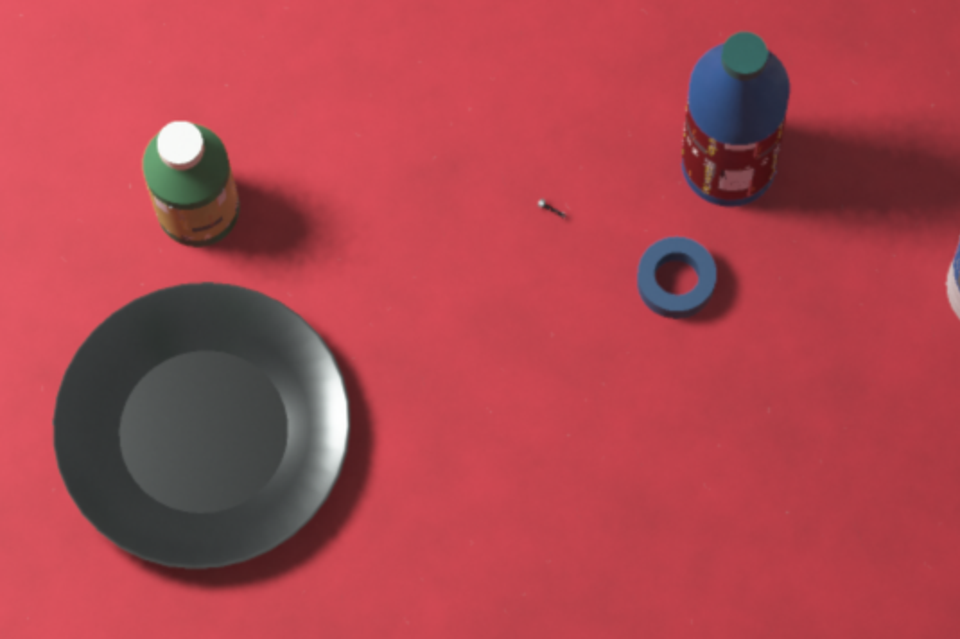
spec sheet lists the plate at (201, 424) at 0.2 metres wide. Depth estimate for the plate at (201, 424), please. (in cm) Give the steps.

Real size: about 20.0 cm, as given
Endpoints: (96, 529), (304, 321)
Apparent size = sqrt((304 - 96)^2 + (529 - 321)^2) = 294 px
Focal length: about 3440 px
Depth = focal length * real size / apparent size = 3440 * 20.0 / 294 = 234.0 cm
